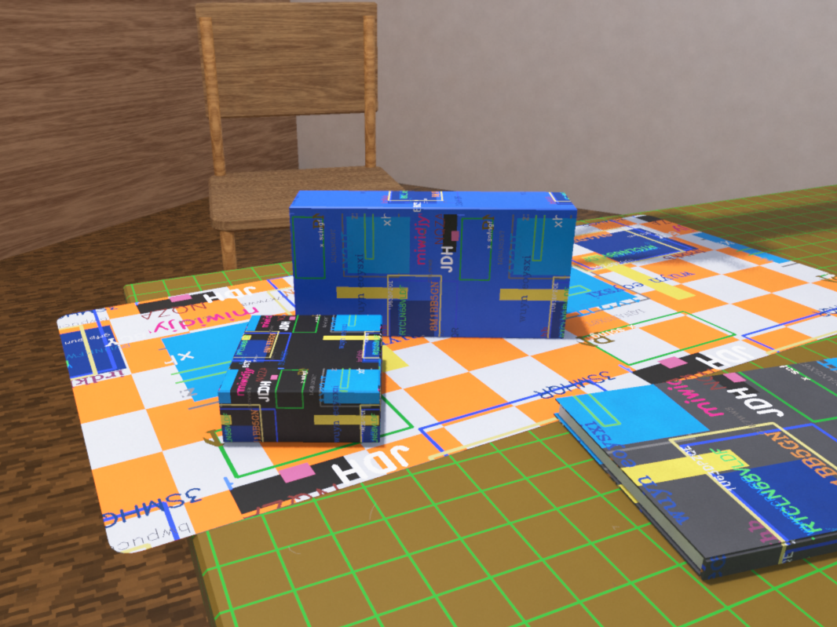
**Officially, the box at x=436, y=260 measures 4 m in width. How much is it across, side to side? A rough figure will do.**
About 4 inches, going by the photo. Is 4 m a typo?

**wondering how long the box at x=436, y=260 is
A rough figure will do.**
7 inches

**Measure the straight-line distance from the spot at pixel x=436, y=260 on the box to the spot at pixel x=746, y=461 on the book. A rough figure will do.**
8 inches

